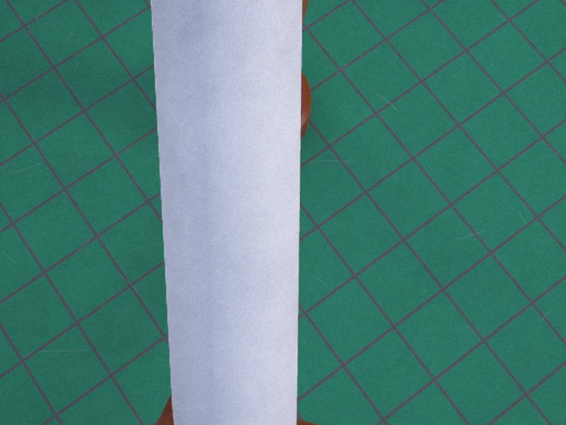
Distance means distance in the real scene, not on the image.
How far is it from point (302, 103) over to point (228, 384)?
~31 cm
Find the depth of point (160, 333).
~48.9 cm
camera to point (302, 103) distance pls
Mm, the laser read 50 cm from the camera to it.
50 cm
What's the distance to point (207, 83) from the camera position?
~19.2 cm
